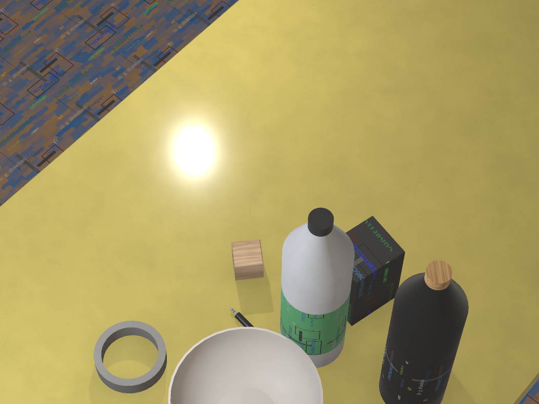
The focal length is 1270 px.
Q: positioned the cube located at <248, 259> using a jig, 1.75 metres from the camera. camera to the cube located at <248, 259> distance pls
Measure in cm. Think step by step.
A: Depth = 175.0 cm (from the question)
So the depth is 175.0 cm.
